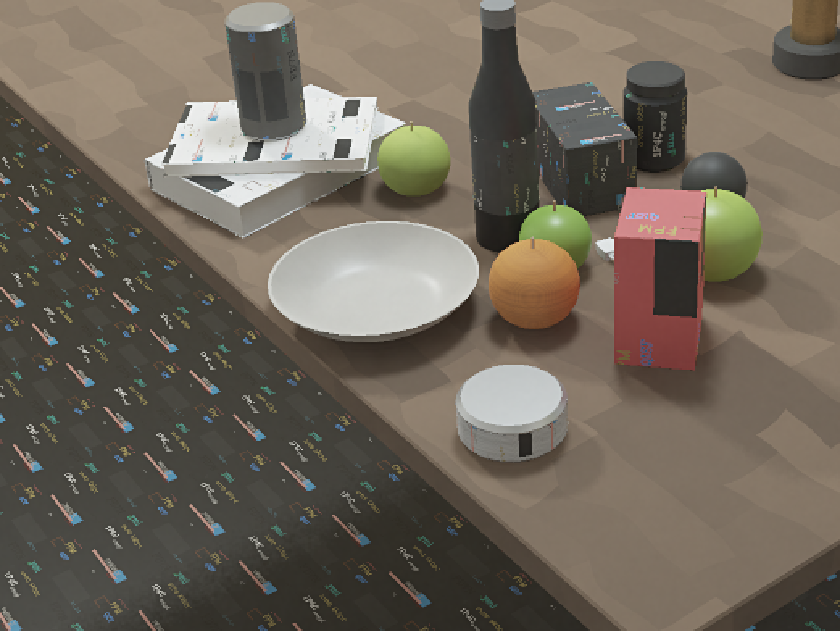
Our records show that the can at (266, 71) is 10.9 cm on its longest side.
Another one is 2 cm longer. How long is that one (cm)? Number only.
12.9
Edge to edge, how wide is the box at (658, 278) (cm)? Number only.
5.6
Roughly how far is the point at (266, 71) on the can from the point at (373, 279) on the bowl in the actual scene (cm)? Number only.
20.3
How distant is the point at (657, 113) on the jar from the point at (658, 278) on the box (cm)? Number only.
26.8
